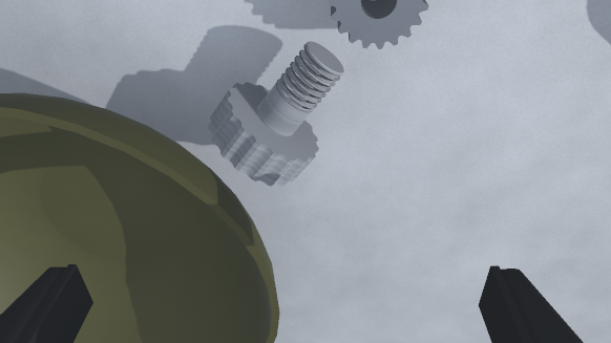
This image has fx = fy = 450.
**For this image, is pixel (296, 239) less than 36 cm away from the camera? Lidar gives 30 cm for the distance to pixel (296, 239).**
Yes.

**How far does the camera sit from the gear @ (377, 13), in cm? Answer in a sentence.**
The camera is 19 cm from the gear @ (377, 13).

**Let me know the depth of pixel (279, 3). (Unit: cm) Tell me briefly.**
Depth: 20.9 cm.

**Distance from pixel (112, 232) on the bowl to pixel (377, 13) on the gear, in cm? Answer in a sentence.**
I get 22 cm.

